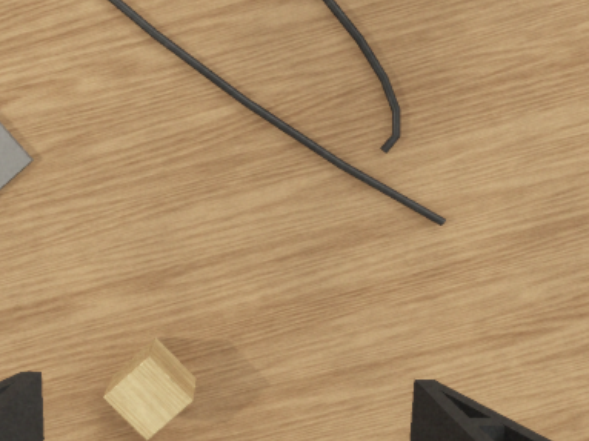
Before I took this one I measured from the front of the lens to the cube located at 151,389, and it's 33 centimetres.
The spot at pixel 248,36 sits 35 centimetres from the camera.
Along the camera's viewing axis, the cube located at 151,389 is 33 centimetres out.
